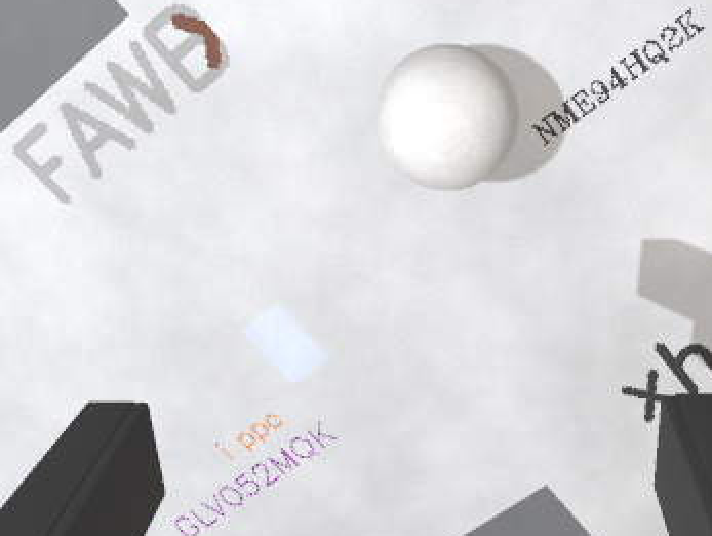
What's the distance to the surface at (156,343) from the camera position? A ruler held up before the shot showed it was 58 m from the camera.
58 m can't be right. It looks like about 0.321 m.

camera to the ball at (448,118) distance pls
0.228 m

